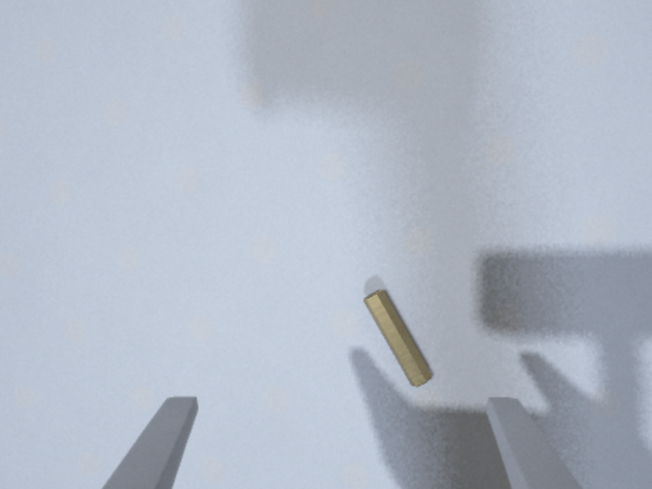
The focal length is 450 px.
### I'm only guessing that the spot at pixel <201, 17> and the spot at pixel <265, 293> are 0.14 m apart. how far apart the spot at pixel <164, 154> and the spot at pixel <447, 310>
0.146 m

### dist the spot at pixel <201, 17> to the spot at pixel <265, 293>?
0.127 m

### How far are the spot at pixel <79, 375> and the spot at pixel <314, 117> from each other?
0.174 m

